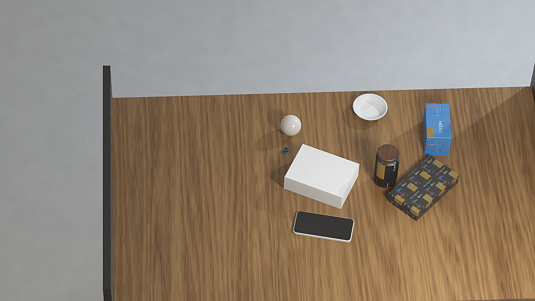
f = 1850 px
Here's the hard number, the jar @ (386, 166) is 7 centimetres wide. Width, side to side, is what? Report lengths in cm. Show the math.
Actual size ~ 7.0 cm (given)
So the width is 7.0 cm.
